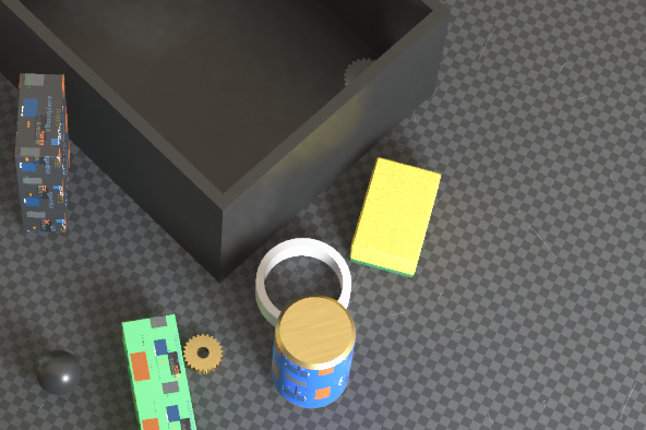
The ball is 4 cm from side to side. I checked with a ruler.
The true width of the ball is 4 cm.
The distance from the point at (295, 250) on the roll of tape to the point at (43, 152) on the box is 28 cm.
